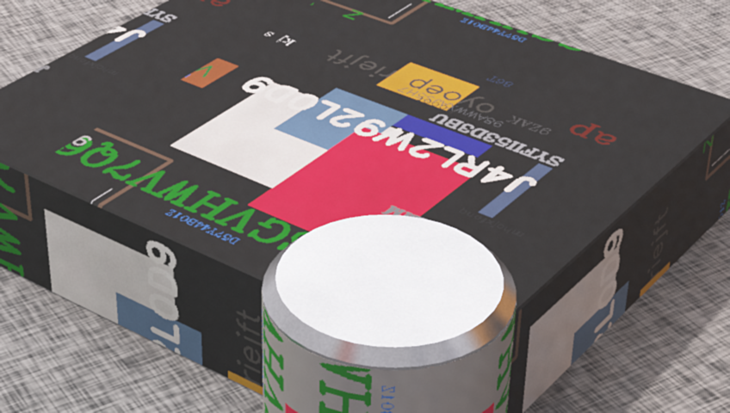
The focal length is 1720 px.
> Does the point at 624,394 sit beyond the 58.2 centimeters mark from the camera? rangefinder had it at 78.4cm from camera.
Yes.
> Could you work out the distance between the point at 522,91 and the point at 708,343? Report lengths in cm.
Approx. 16.5 centimeters.
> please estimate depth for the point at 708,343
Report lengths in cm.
Approx. 81.8 centimeters.
